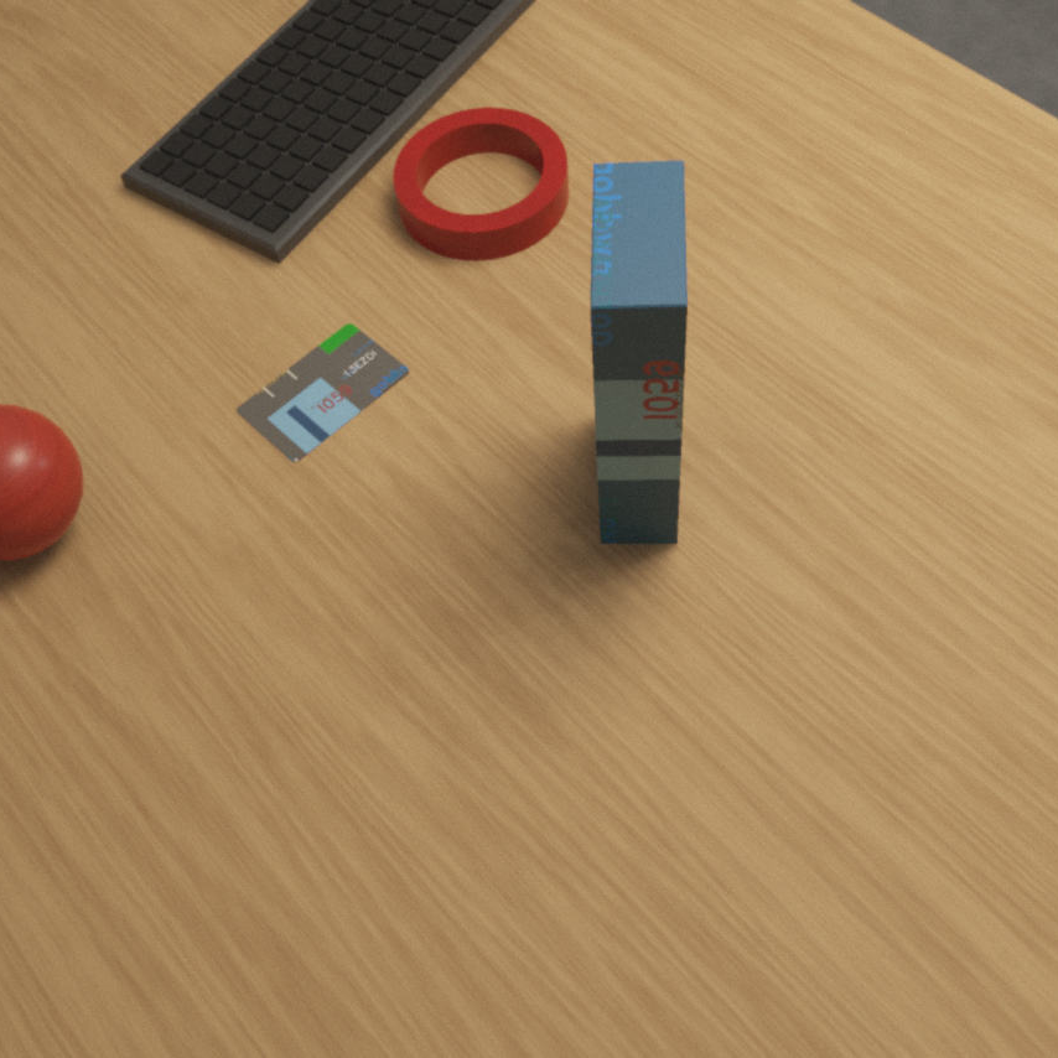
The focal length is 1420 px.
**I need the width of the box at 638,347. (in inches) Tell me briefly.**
About 1.5 inches across.

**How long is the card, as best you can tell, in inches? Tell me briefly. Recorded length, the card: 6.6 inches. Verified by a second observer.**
It's 6.6 inches, as stated.

